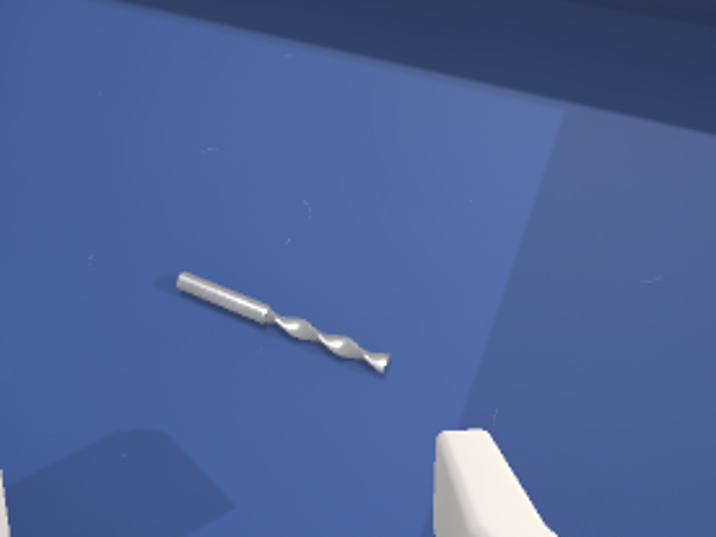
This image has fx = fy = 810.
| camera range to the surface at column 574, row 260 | 6.9 inches |
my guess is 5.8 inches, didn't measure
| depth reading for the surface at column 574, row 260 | 6.9 inches |
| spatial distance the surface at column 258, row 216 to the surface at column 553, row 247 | 2.7 inches |
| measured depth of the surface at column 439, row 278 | 7.1 inches |
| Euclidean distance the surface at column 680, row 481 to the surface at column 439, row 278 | 2.3 inches |
